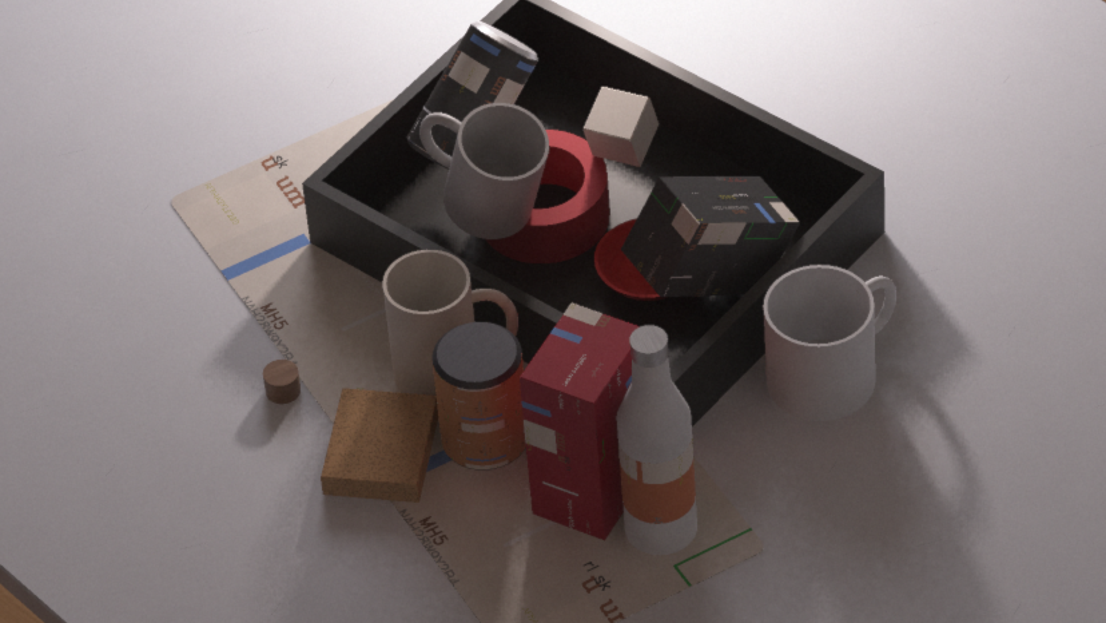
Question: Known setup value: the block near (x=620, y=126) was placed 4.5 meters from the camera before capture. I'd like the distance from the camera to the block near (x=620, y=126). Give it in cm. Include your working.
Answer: Depth = 450.0 cm (as stated)
No estimate is needed, so the answer is 450.0 cm.
